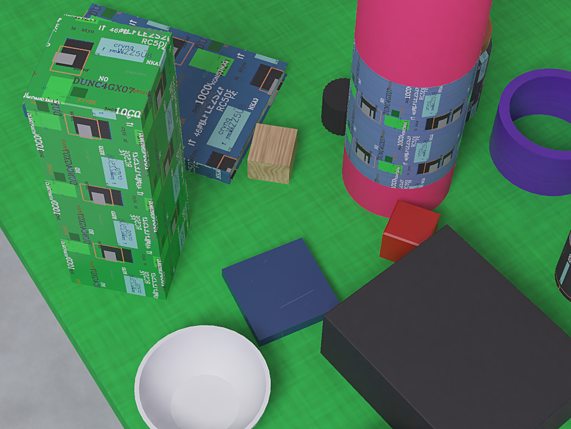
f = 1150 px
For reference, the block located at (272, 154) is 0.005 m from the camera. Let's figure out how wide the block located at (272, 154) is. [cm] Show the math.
0.005 m can't be right, so I'll go by the picture.
Distance from the camera ≈ 89.6 cm
Edge pixels: (250, 150), (294, 157)
Size in pixels = √((294 − 250)² + (157 − 150)²) = 45 px
Real size = distance from the camera × size in pixels / focal length = 89.6 × 45 / 1150 = 3.5 cm
